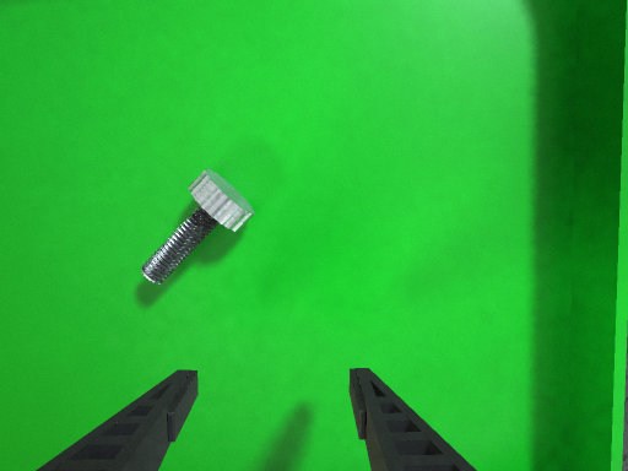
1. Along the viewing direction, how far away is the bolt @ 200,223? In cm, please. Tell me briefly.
Somewhere near 15.4 centimetres.
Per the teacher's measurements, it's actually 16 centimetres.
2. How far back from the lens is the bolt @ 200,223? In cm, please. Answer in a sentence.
I'll go with the given 16 centimetres.
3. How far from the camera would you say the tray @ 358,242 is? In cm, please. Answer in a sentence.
The depth is 17.6 centimetres.
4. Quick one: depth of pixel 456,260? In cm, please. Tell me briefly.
17.6 centimetres from the camera.
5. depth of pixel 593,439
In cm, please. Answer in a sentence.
It's 16.8 centimetres away.
